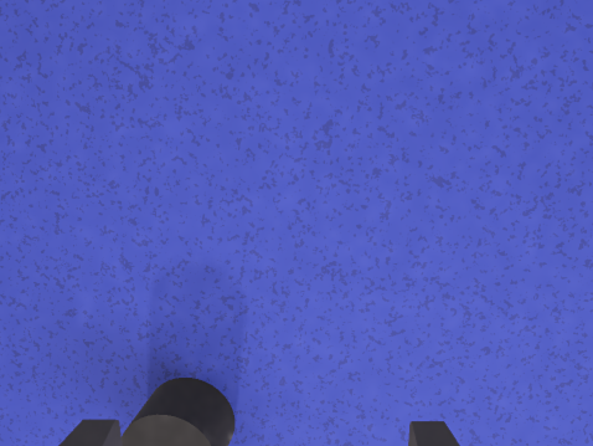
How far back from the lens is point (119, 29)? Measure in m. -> ~0.174 meters.
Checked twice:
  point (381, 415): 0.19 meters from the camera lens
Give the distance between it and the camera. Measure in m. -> 0.19 meters.
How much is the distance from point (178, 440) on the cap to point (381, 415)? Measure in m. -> ~0.062 meters.
